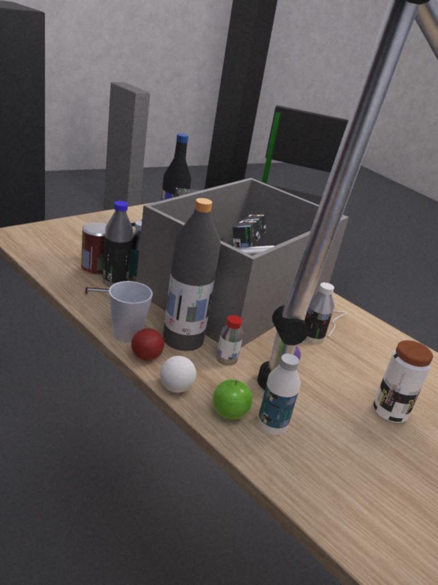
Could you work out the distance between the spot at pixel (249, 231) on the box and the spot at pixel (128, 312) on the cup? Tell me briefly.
About 325 mm.

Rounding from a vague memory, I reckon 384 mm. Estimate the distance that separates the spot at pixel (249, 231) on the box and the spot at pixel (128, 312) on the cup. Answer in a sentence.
That's roughly 325 mm.

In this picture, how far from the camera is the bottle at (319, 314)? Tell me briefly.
Around 1191 mm.

